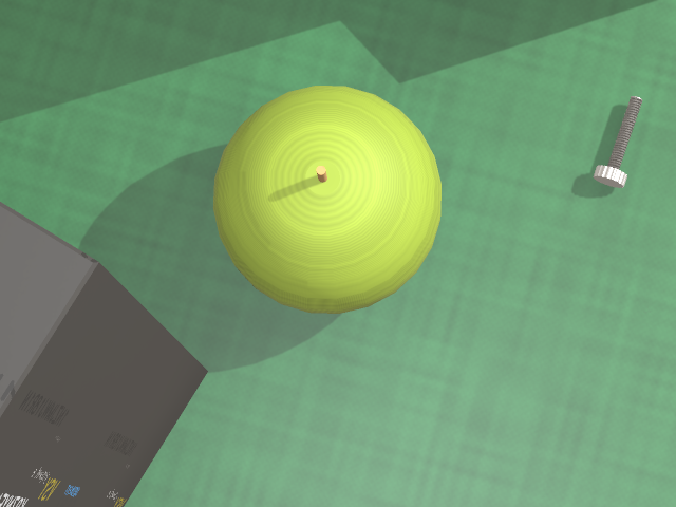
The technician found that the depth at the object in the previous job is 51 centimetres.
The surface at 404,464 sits 57.5 centimetres from the camera.
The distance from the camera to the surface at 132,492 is 57.7 centimetres.
